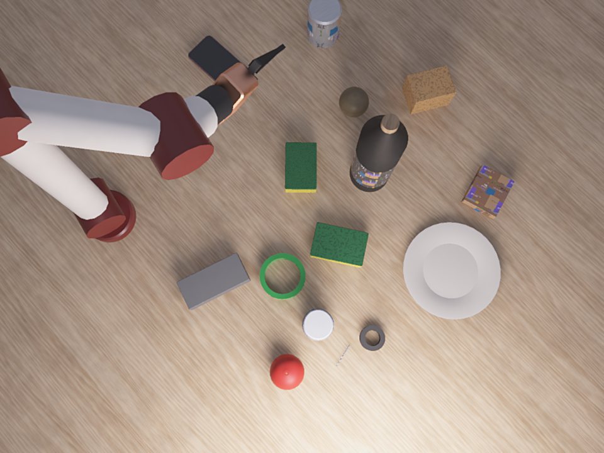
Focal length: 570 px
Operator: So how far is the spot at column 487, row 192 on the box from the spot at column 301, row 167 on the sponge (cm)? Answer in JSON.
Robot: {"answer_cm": 40.8}
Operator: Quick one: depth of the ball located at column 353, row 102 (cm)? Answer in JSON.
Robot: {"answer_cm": 122.6}
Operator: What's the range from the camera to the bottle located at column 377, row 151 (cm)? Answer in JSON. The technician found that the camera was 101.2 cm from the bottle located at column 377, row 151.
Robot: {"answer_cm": 101.2}
